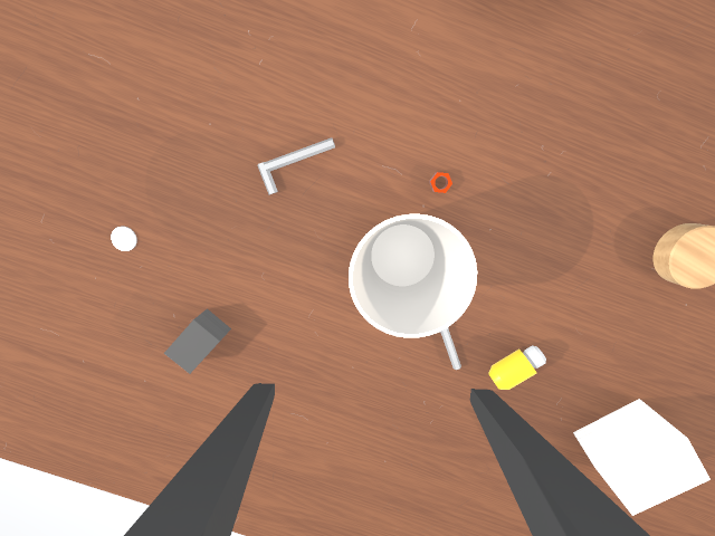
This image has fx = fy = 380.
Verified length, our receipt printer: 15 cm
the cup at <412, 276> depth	33 cm
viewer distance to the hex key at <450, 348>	35 cm
